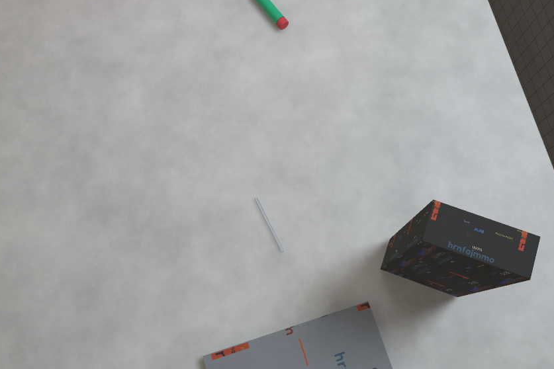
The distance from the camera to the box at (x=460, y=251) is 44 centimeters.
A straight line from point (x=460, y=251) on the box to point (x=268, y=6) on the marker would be 43.5 centimeters long.
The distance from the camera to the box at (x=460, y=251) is 44 centimeters.
